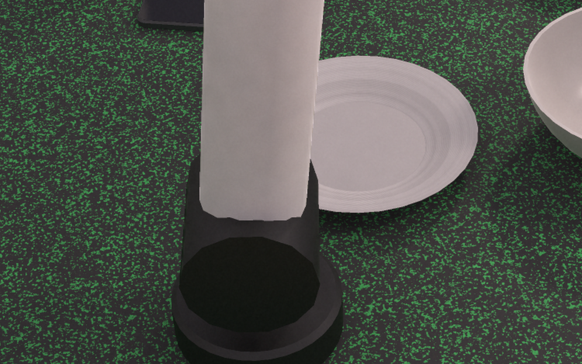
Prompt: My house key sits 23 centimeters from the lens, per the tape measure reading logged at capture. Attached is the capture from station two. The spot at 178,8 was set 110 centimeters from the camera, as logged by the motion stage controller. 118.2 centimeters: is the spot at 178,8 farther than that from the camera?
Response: No

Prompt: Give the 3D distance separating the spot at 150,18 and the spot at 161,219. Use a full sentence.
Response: The spot at 150,18 and the spot at 161,219 are 20.2 centimeters apart.

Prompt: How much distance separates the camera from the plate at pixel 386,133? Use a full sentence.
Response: The range from the camera to the plate at pixel 386,133 is 99.4 centimeters.

